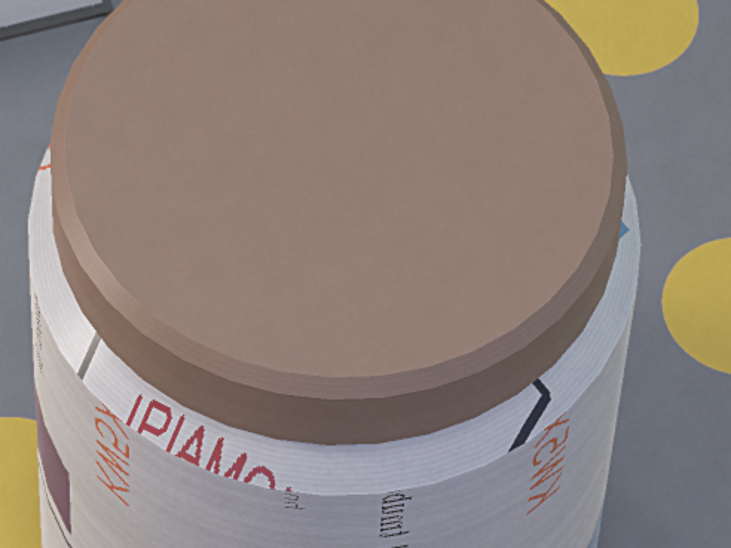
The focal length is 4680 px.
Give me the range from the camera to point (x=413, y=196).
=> roughly 59.9 cm
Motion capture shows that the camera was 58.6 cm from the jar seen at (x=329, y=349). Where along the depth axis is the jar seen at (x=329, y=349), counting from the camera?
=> 58.6 cm
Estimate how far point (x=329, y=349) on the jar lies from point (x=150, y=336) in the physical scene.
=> roughly 2.3 cm
